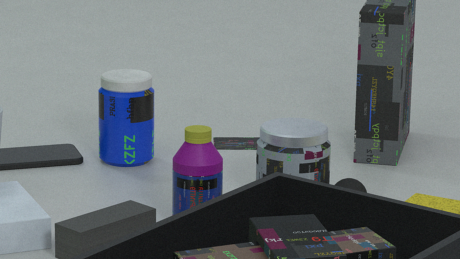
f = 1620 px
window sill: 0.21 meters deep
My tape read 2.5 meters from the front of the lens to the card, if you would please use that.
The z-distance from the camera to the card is 2.5 meters.
